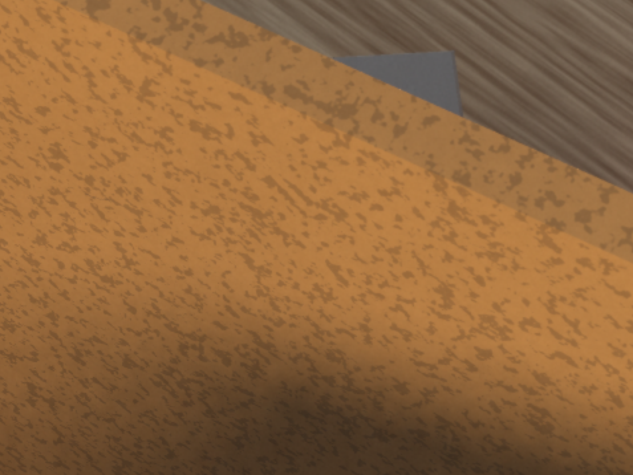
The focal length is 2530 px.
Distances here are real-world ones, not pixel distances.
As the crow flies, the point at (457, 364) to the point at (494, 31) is 20.2 centimeters.
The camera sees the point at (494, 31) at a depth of 39.2 centimeters.
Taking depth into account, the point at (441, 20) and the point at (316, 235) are 20.6 centimeters apart.
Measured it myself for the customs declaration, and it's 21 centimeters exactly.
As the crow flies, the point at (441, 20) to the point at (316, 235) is 21 centimeters.
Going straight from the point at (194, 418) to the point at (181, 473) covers 1.3 centimeters.
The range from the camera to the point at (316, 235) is 19.4 centimeters.
